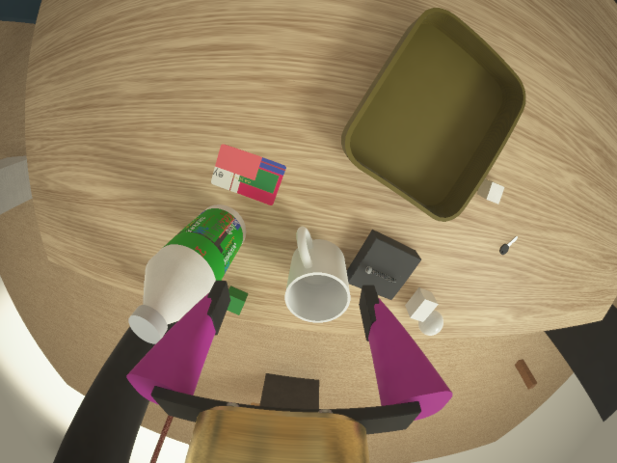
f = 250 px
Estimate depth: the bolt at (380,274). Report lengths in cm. Looks like 31 cm.
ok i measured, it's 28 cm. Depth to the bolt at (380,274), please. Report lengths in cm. It's 28 cm.
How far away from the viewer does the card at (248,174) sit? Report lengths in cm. The depth is 27 cm.
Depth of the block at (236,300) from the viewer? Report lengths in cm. It's 32 cm away.
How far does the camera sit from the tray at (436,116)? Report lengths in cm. The depth is 23 cm.
